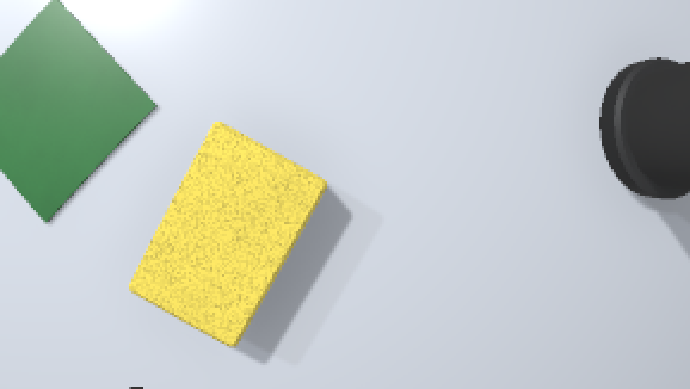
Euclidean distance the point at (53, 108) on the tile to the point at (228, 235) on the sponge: 134 millimetres
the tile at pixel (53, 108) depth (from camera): 280 millimetres
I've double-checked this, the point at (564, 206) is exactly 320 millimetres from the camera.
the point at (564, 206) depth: 320 millimetres
